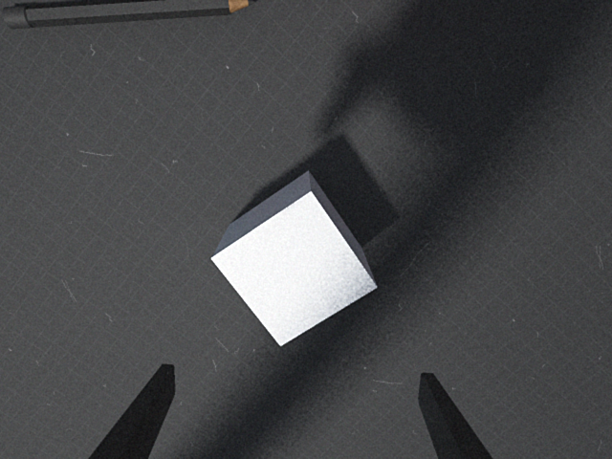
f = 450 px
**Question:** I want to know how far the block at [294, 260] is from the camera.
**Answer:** Around 22.3 centimeters.

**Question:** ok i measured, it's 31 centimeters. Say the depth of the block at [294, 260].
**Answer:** 31 centimeters.

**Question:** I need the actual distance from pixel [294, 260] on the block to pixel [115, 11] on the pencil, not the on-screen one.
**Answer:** Around 22.4 centimeters.

